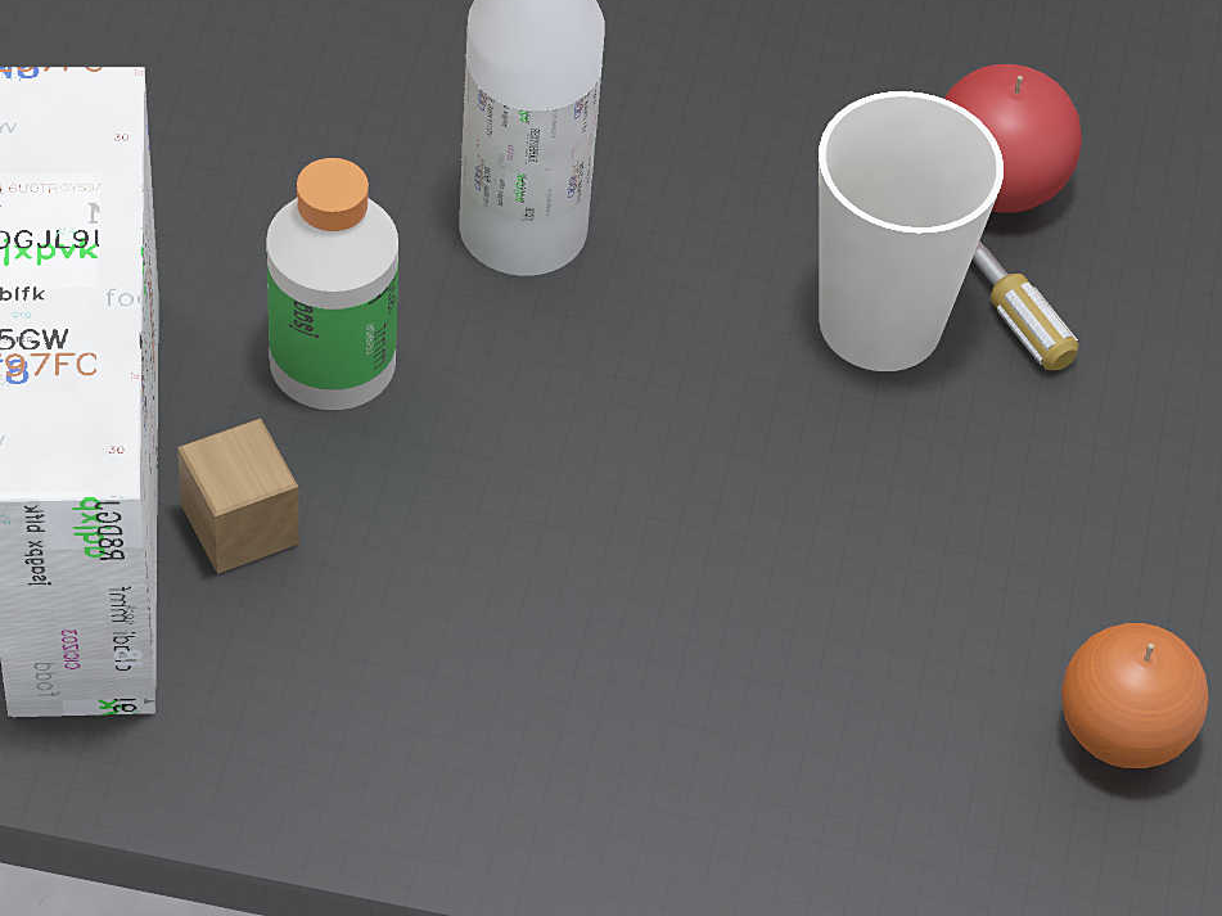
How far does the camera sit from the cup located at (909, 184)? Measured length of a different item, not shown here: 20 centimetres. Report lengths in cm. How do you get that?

Physical span ~ 7.3 cm
Opposite edges: (819, 231), (982, 231)
Apparent span = 982 - 819 = 163 px
Focal length ~ 3670 px
Depth = focal length * physical span / apparent span = 3670 * 7.3 / 163 = 164.4 cm
